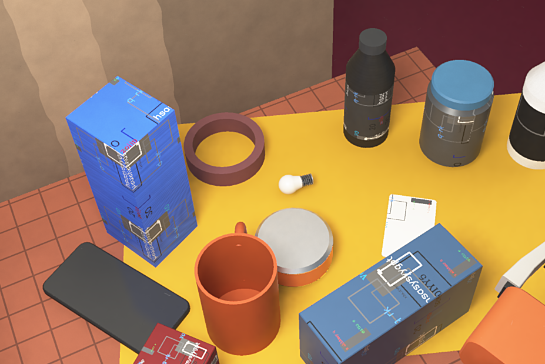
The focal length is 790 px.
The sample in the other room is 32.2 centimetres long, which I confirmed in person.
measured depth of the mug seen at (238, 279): 83.6 centimetres
